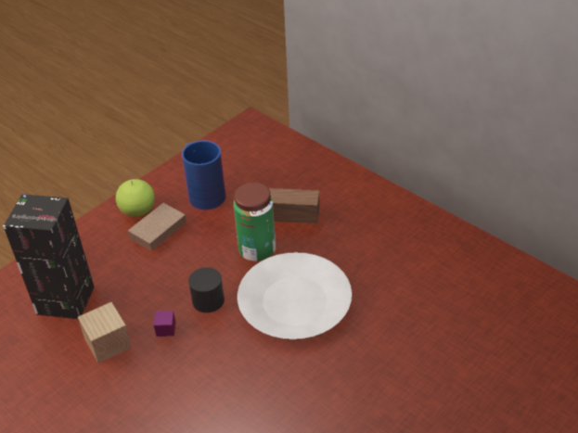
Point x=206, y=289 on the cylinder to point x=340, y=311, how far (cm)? 21 cm
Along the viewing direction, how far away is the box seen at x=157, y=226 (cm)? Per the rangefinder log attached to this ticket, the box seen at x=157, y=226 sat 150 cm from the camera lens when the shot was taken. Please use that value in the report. 150 cm
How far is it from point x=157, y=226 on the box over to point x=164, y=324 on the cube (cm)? 23 cm
